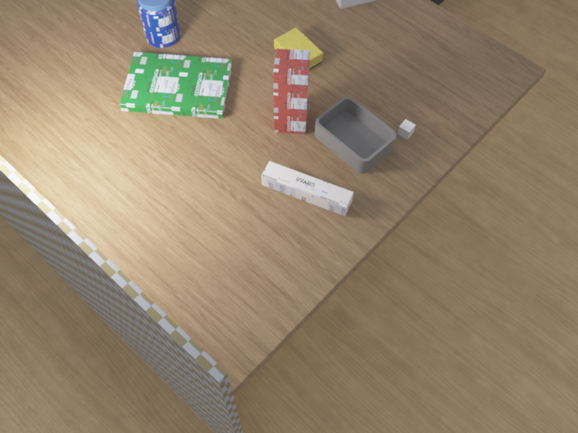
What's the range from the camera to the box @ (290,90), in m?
Roughly 1.37 m.
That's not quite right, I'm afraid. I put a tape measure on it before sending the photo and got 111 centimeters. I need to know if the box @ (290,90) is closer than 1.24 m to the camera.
Yes.
